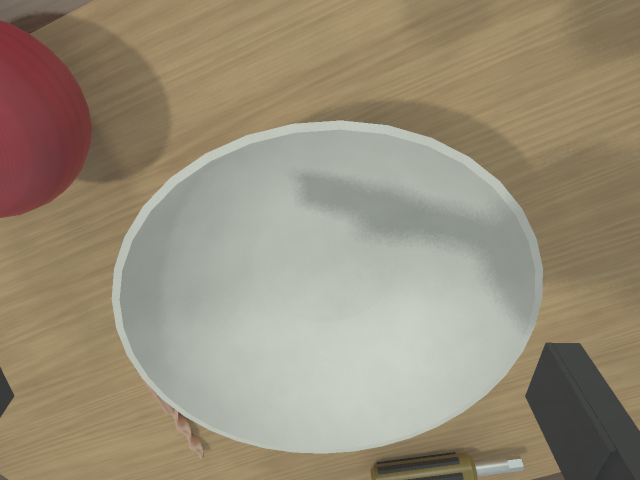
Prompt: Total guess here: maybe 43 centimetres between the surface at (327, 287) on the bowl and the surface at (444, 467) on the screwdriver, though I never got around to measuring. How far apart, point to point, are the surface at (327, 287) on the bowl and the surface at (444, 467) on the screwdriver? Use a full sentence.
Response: Measured point to point, the surface at (327, 287) on the bowl and the surface at (444, 467) on the screwdriver are 16.6 centimetres apart.

